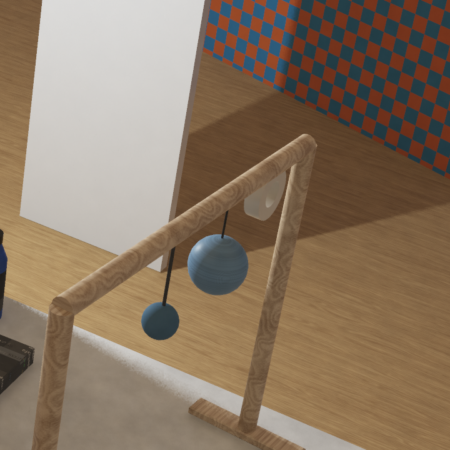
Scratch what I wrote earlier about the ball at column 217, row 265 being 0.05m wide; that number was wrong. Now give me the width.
It's about 0.07m across.

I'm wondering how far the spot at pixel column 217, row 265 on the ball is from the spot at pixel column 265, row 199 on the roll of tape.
Looks like 0.13m.

